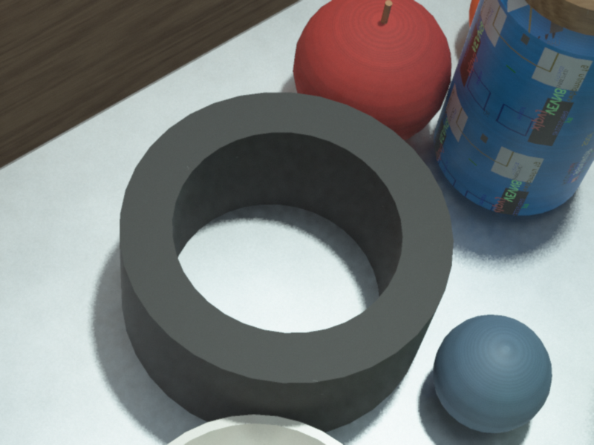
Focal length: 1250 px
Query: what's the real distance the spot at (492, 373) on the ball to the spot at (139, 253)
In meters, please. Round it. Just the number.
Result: 0.12
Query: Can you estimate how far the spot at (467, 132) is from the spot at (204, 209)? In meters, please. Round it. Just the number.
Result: 0.1
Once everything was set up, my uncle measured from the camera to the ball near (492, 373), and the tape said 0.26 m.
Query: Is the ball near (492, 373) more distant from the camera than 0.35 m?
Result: No.
